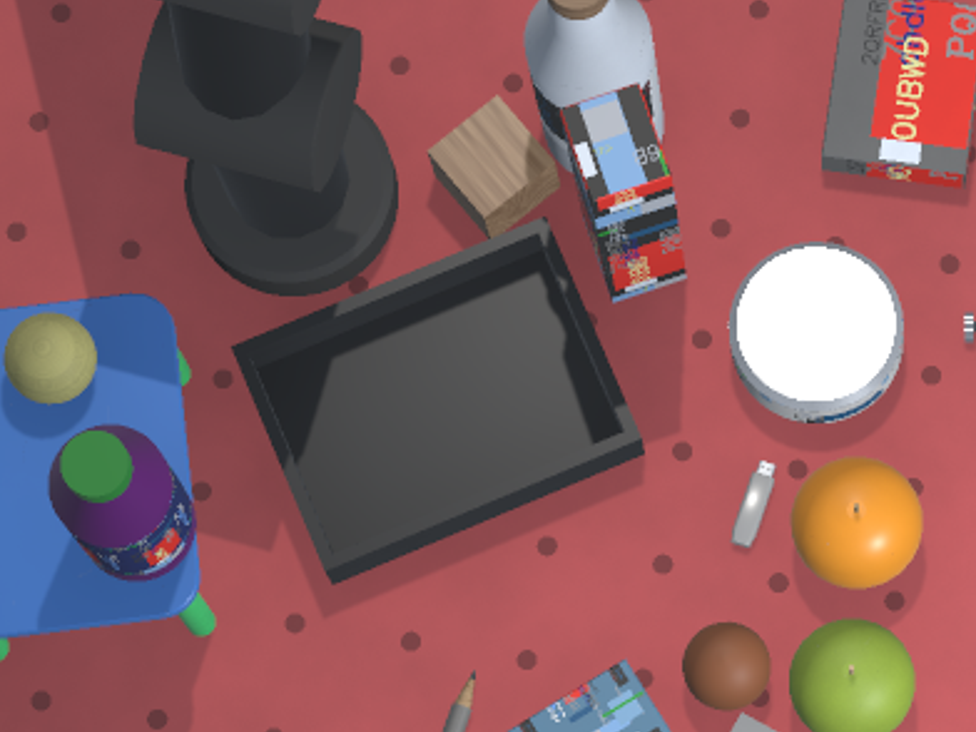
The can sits 2.37 m from the camera.
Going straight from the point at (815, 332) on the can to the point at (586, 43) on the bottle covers 0.21 m.
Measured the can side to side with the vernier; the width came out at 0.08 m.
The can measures 0.08 m across.
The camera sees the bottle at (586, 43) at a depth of 2.16 m.
